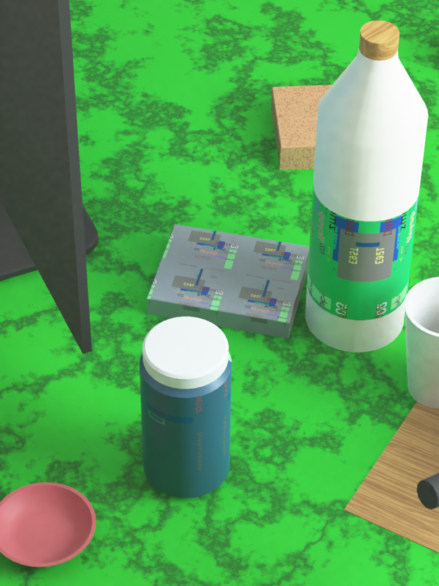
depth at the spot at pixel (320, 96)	1.72 m
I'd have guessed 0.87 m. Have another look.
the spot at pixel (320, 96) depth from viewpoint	1.72 m
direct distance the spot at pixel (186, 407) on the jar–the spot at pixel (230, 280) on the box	0.26 m
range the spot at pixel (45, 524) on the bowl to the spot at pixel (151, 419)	0.13 m
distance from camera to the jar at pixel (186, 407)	1.31 m
